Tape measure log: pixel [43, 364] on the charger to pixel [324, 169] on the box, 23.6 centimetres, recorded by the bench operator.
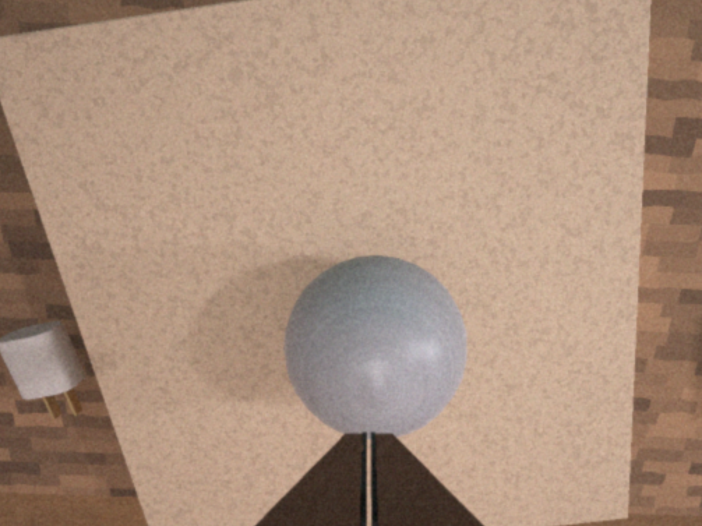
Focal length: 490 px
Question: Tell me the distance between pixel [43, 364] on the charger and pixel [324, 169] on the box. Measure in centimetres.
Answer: I get 23.6 cm.

